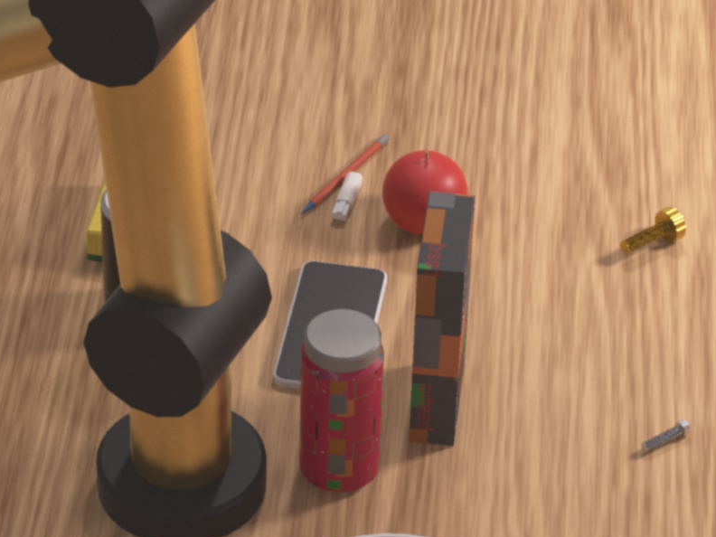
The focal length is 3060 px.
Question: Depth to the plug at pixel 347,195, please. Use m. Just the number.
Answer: 2.59

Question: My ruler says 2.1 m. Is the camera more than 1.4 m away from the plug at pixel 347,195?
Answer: Yes.

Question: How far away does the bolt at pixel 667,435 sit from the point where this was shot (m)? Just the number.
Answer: 1.94

